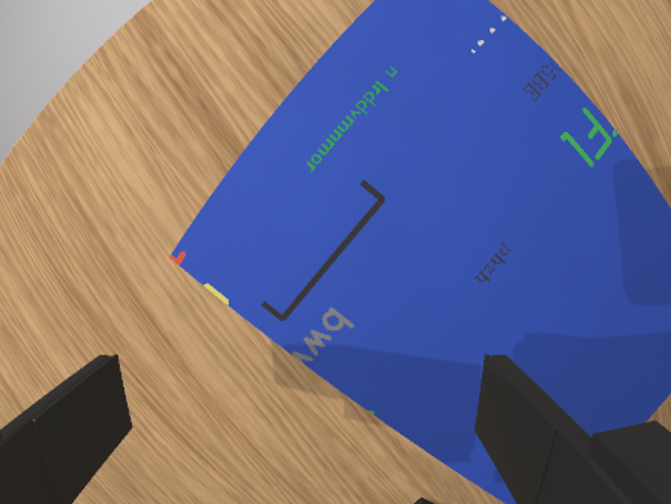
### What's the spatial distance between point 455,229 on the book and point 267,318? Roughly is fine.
6 cm

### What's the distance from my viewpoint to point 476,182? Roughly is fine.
12 cm

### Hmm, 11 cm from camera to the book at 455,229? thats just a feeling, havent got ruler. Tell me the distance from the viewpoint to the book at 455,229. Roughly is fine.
12 cm

